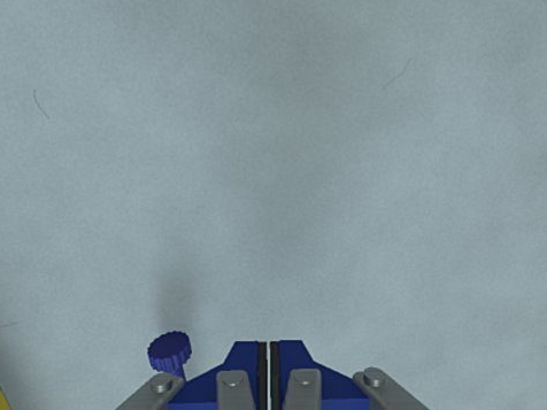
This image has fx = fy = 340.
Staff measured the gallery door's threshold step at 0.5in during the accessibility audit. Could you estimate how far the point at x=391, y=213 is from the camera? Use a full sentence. The depth of the point at x=391, y=213 is 4in.
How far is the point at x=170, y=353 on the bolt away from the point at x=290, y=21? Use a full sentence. The Euclidean distance from the point at x=170, y=353 on the bolt to the point at x=290, y=21 measures 3.7in.
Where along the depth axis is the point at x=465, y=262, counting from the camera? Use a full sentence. The camera depth at the point at x=465, y=262 is 4.3in.
